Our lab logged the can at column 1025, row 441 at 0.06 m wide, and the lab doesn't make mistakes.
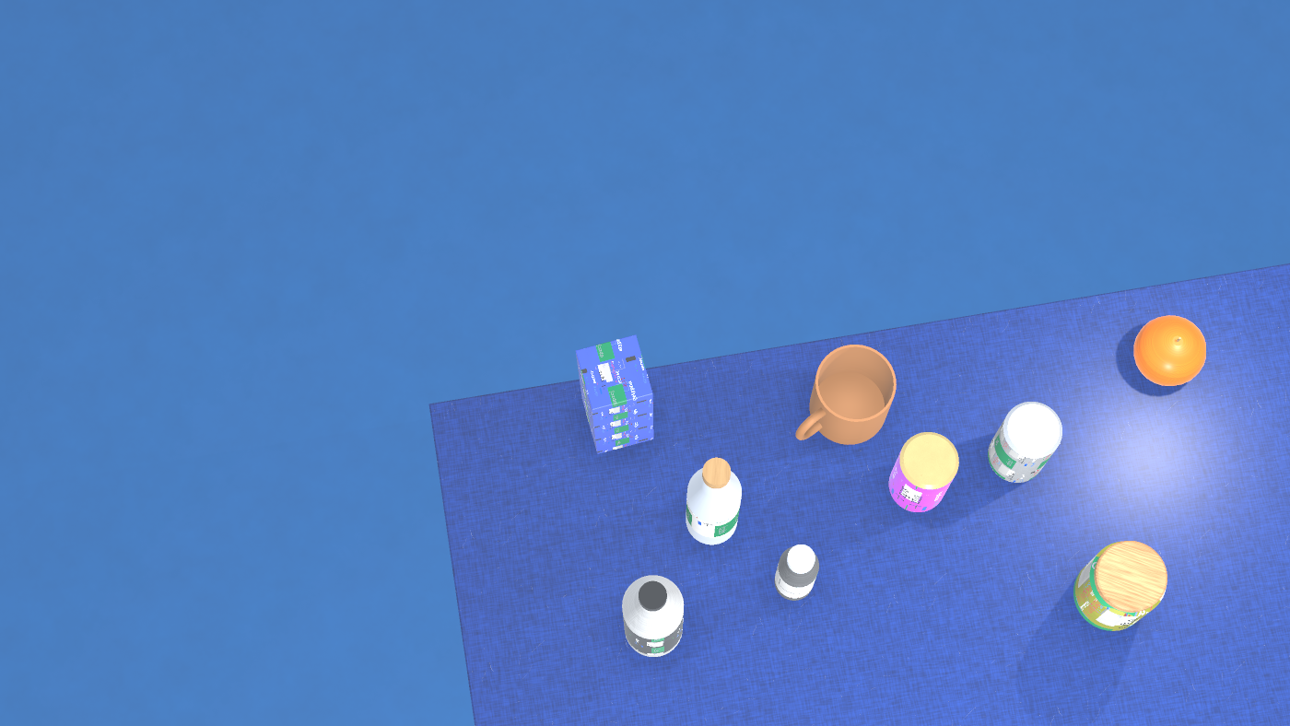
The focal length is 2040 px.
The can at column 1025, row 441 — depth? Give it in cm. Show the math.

Real size ≈ 6.0 cm (your figure)
Edges: (1000, 426), (1048, 458)
Apparent size = √((1048 - 1000)² + (458 - 426)²) = 58 px
Distance = focal length · real size / apparent size = 2040 · 6.0 / 58 = 211.0 cm
